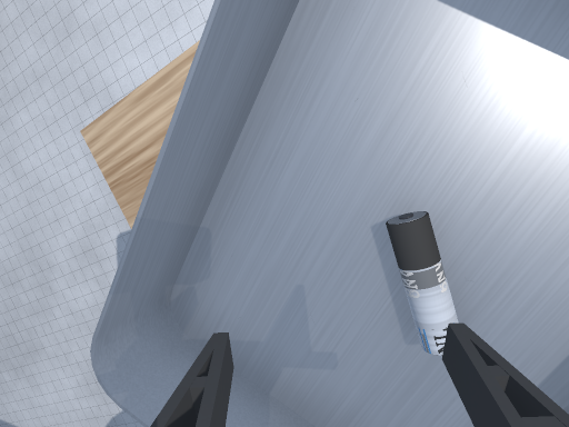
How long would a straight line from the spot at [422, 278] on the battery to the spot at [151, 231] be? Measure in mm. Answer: Approx. 134 mm.
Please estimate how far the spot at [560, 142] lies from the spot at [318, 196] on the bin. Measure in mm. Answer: Approx. 115 mm.
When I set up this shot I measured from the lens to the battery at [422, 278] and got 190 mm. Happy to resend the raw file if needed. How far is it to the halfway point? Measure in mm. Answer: 95 mm.
